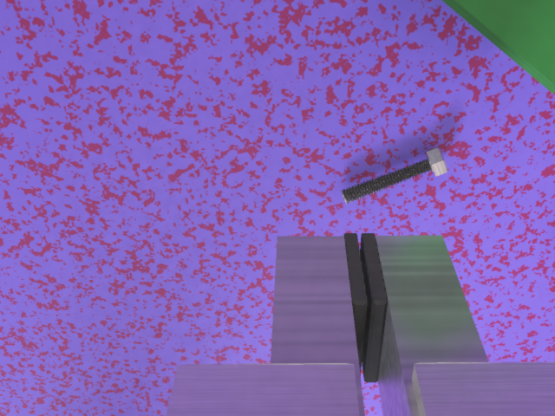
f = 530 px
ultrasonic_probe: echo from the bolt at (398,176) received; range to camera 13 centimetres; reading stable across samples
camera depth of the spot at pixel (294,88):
12.2 centimetres
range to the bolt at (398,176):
13 centimetres
